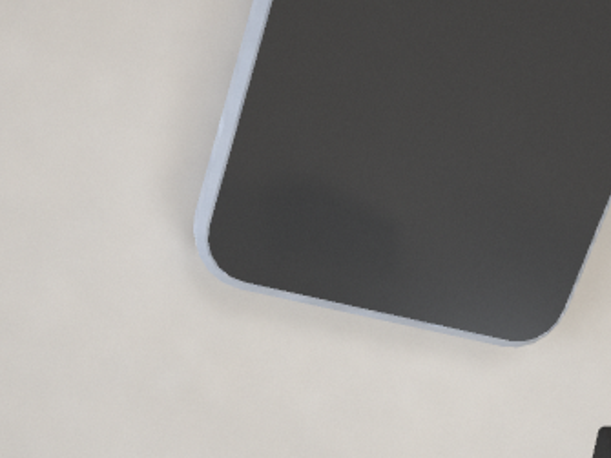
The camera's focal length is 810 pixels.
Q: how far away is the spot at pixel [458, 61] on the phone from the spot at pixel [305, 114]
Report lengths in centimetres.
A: roughly 2.8 centimetres
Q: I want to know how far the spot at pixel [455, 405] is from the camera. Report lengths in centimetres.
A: roughly 16.9 centimetres
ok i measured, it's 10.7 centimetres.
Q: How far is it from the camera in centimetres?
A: 10.7 centimetres
